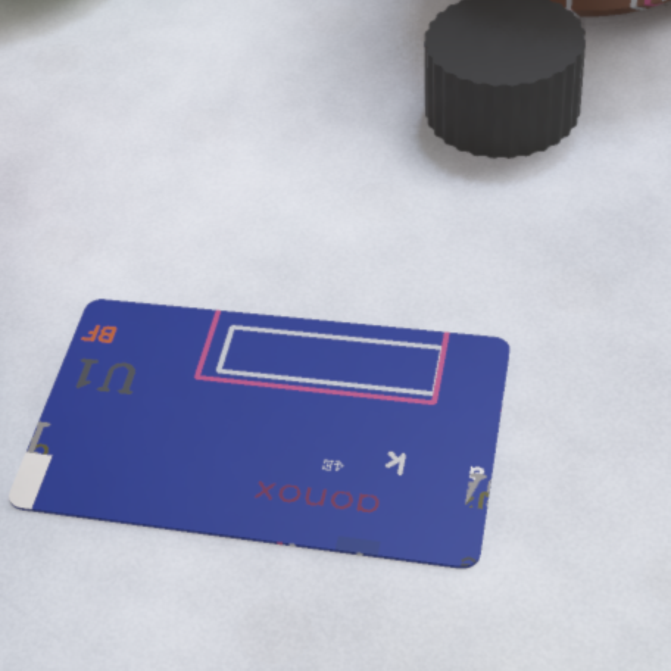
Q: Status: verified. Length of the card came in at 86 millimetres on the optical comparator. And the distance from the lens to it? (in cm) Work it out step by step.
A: Real size = 8.6 cm, as given
Edges: (49, 395), (495, 455)
Size in the image = √((495 − 49)² + (455 − 395)²) = 450 px
Focal length ≈ 1520 px
Depth = focal length × real size ÷ size in the image = 1520 × 8.6 ÷ 450 = 29.0 cm
